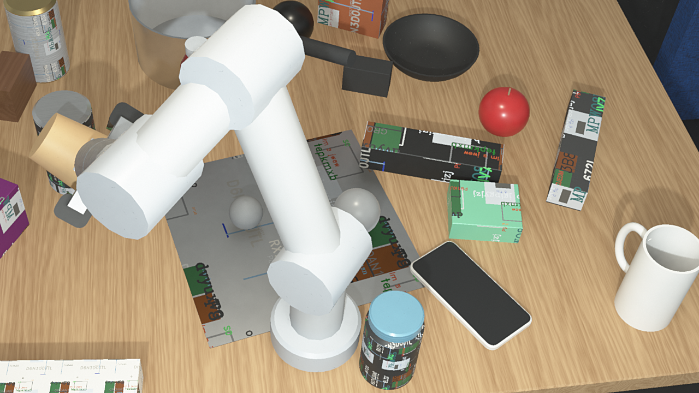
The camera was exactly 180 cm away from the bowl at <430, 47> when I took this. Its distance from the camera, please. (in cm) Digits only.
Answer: 180
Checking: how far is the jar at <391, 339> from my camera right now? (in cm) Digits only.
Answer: 122.1
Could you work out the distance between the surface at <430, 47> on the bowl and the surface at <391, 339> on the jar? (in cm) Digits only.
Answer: 75
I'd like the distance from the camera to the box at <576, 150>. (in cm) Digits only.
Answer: 158.4
